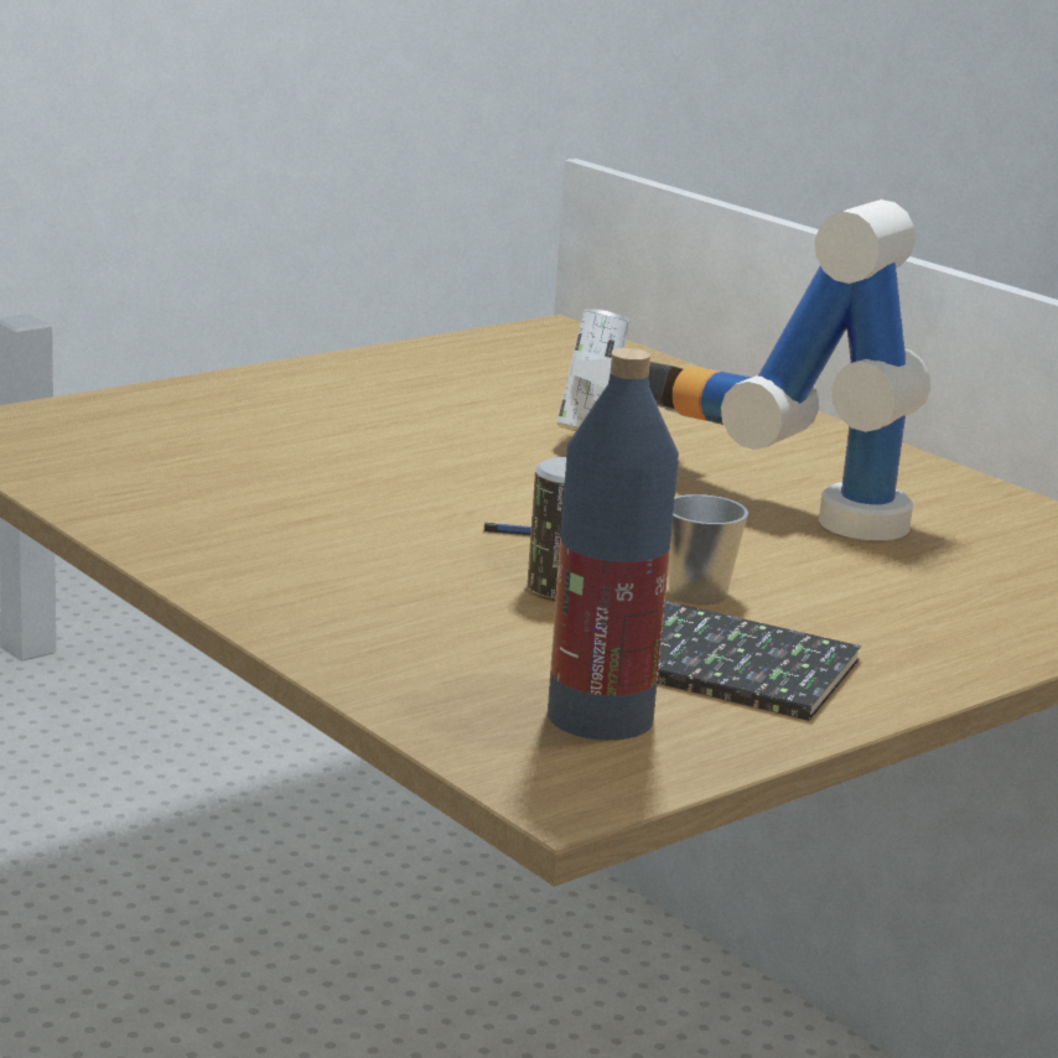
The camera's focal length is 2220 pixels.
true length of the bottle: 0.32 meters.
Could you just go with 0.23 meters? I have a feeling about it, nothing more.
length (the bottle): 0.32 meters.
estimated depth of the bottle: 1.73 meters.
